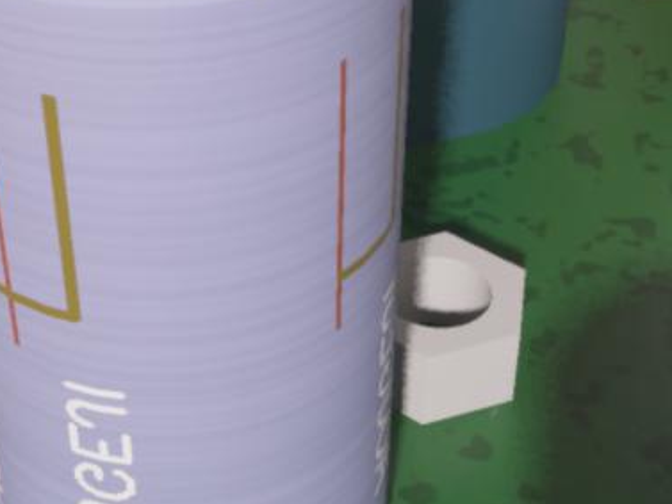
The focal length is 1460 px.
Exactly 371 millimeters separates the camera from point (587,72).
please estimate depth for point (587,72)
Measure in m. 0.371
